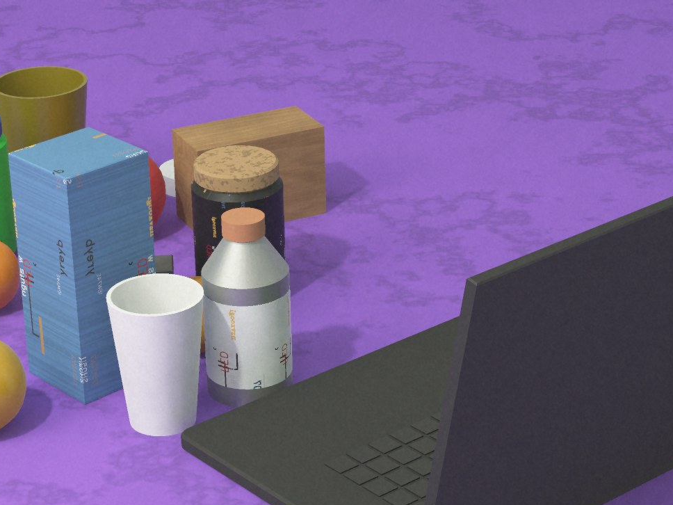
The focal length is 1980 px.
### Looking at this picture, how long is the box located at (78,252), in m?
0.19

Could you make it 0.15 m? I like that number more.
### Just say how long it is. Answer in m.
0.19

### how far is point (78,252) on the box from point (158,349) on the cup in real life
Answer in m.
0.09

